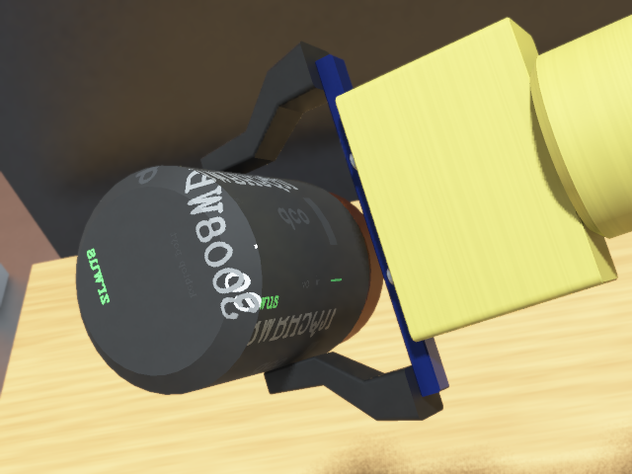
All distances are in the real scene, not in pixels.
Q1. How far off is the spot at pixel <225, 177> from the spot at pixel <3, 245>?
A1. ~1.882 meters

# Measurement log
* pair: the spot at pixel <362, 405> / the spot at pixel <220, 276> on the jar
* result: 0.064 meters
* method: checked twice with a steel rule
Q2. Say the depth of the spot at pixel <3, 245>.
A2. That's 2.195 meters.

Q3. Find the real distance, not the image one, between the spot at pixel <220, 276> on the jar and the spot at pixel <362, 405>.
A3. That's given as 0.064 meters.

